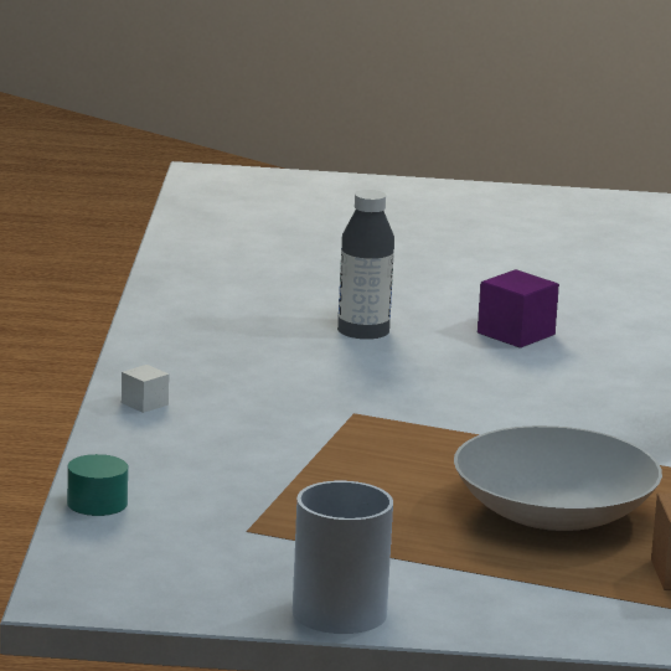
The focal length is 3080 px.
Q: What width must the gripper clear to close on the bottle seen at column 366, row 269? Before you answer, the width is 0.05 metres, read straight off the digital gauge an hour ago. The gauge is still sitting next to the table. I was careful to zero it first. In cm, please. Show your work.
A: Physical size = 5.0 cm (your figure)
So the width is 5.0 cm.
